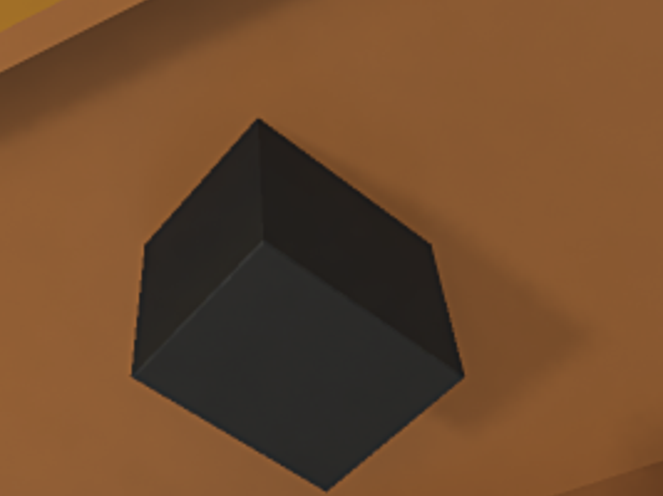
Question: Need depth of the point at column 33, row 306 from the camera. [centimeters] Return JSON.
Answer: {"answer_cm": 20.4}

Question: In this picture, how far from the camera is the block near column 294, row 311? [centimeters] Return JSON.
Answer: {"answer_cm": 16.3}

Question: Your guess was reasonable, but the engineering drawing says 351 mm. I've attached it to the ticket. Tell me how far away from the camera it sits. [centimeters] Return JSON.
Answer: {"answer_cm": 35.1}

